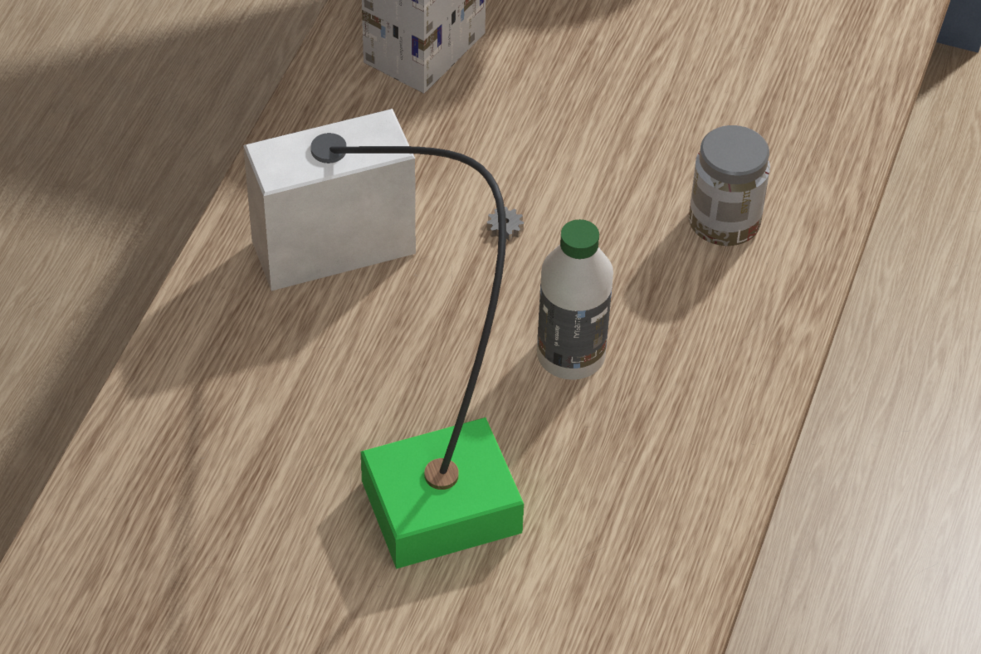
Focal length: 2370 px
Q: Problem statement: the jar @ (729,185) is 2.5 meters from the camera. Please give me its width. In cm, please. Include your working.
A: Distance from the camera ≈ 250.0 cm (as stated)
Edge pixels: (693, 180), (766, 190)
Size in pixels = √((766 - 693)² + (190 - 180)²) = 74 px
Actual size = distance from the camera · size in pixels / focal length = 250.0 · 74 / 2370 = 7.8 cm
